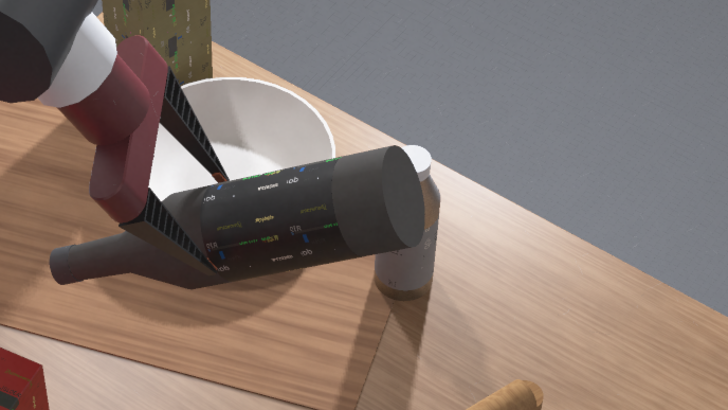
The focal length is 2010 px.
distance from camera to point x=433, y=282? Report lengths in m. 1.77 metres.
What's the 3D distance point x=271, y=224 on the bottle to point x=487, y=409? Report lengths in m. 0.21 metres.
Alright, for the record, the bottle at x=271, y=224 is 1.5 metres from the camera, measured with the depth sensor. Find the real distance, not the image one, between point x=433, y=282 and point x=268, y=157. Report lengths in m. 0.21 metres.
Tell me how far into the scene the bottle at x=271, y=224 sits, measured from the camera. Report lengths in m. 1.5 metres.
